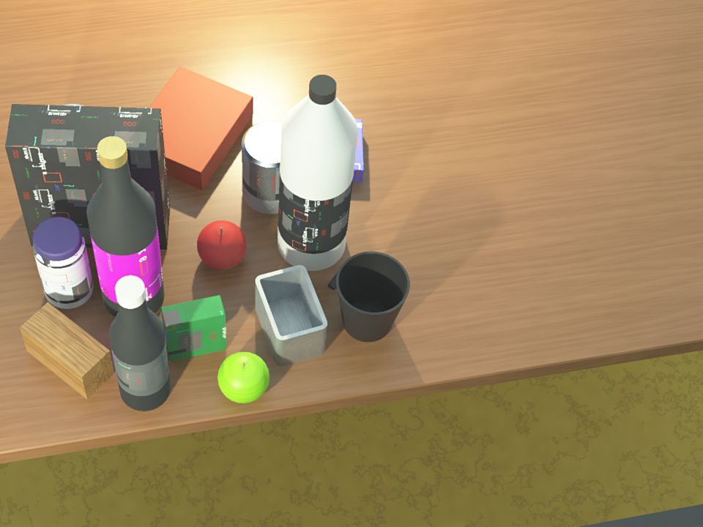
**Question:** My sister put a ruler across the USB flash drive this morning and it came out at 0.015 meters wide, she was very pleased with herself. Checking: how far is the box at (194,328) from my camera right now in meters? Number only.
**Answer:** 1.51

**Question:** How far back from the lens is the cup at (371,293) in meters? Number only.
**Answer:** 1.61

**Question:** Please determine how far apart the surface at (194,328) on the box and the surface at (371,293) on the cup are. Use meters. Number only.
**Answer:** 0.24

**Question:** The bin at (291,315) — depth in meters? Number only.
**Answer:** 1.6

